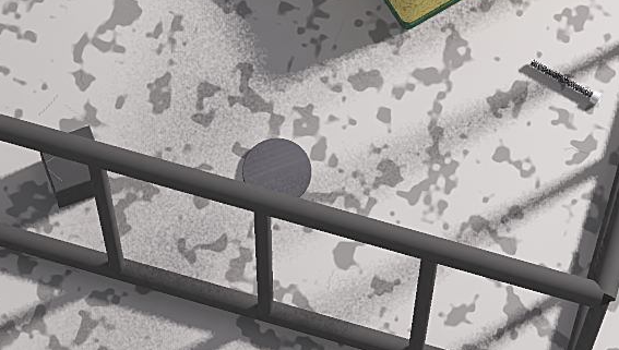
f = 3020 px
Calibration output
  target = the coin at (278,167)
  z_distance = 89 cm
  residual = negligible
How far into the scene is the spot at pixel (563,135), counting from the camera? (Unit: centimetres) 89.5
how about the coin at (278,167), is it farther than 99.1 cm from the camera No
